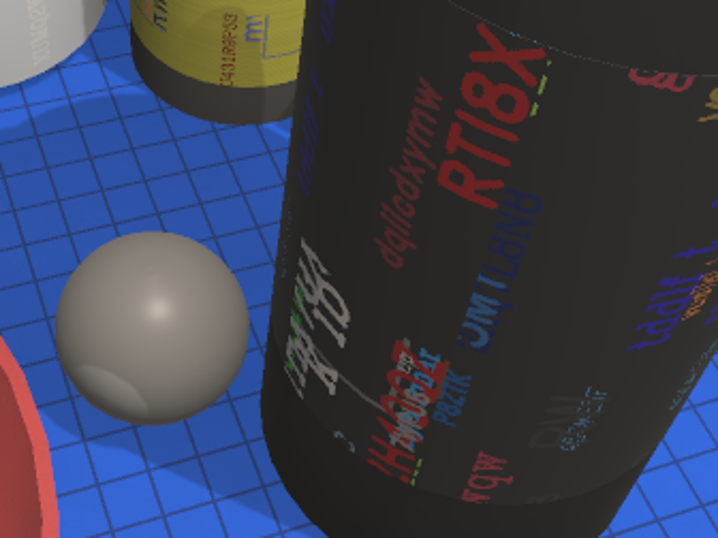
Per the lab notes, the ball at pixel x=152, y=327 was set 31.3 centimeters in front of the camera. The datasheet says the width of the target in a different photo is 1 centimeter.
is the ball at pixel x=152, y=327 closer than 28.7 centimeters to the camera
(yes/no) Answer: no
